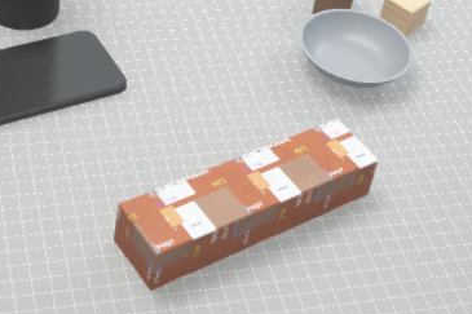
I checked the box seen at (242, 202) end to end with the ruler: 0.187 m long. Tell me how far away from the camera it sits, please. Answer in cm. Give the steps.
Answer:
Actual span ≈ 18.7 cm (from the question)
Opposite edges: (123, 252), (362, 146)
Apparent span = √((362 - 123)² + (252 - 146)²) = 261 px
Focal length ≈ 1110 px
Distance = focal length · actual span / apparent span = 1110 · 18.7 / 261 = 79.5 cm
